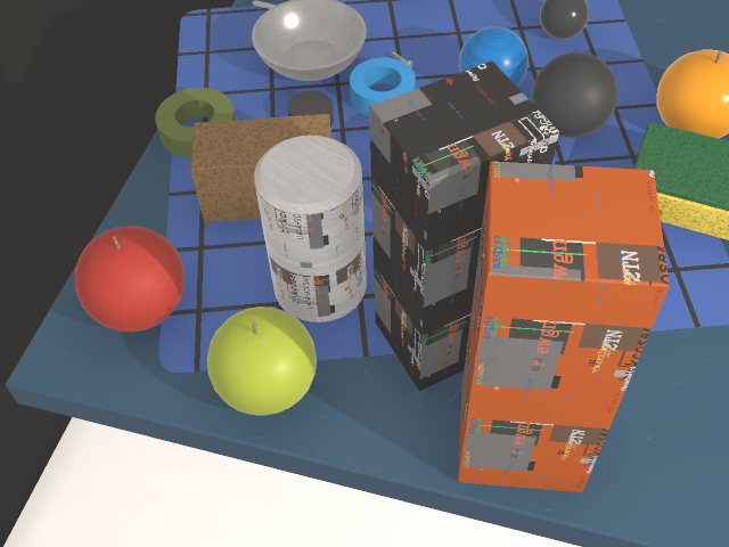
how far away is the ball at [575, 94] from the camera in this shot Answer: 667 mm
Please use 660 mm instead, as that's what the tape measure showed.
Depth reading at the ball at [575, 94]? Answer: 660 mm
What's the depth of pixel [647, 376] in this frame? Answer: 575 mm
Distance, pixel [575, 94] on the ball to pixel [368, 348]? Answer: 251 mm
